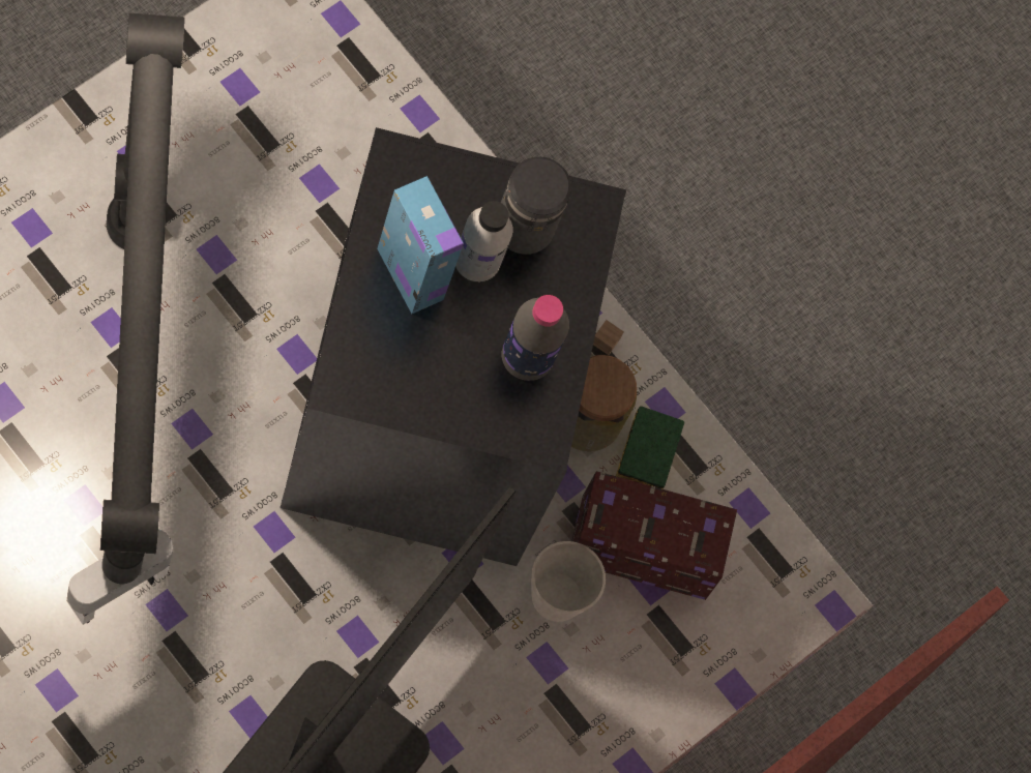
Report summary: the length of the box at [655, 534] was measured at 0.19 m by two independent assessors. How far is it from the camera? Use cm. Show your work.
Actual size ≈ 19.0 cm (as stated)
Endpoints: (578, 515), (726, 556)
Size in the image = sqrt((726 - 578)^2 + (556 - 515)^2) = 154 px
Focal length ≈ 3330 px
Distance from the camera = focal length * actual size / size in the image = 3330 * 19.0 / 154 = 410.8 cm
